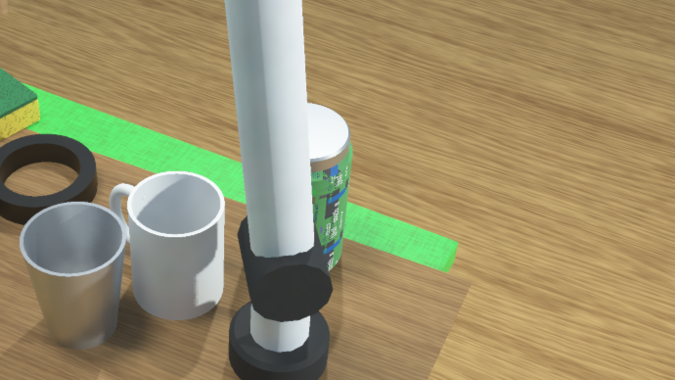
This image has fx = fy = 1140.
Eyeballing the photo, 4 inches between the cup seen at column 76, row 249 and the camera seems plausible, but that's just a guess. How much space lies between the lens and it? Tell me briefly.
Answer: Maybe 37.3 inches.
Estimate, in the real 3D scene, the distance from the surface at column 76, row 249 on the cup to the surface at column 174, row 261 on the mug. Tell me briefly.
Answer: About 3.5 inches, straight-line.
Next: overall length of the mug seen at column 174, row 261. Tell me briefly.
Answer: Around 4.9 inches long.
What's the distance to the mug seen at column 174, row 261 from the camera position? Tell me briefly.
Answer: 36 inches, roughly.
